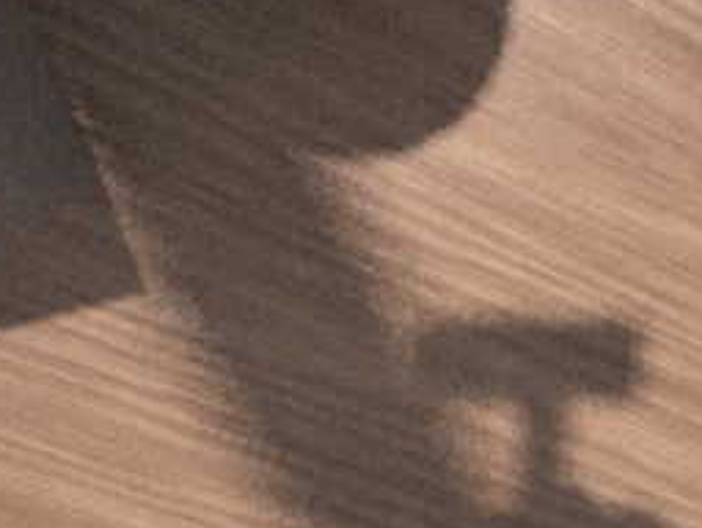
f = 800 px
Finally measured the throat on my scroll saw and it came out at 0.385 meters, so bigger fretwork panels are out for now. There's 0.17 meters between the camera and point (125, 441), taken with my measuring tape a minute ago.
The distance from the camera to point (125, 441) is 0.17 meters.
